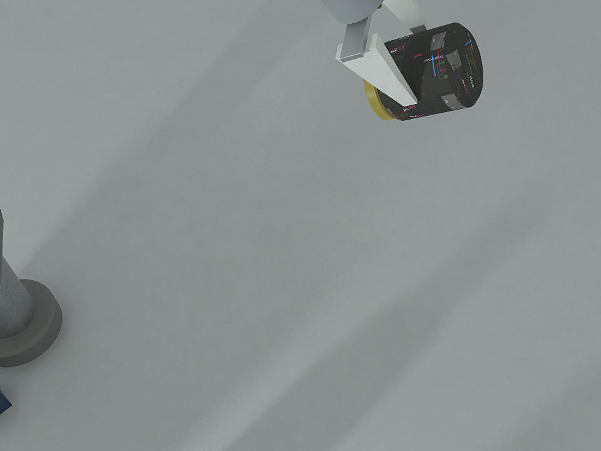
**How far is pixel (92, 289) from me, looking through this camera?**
94.6 cm

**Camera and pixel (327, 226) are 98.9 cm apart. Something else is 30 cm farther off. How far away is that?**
128.9 cm

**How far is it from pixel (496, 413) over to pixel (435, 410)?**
7 cm

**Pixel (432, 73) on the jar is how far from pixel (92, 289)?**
54.4 cm

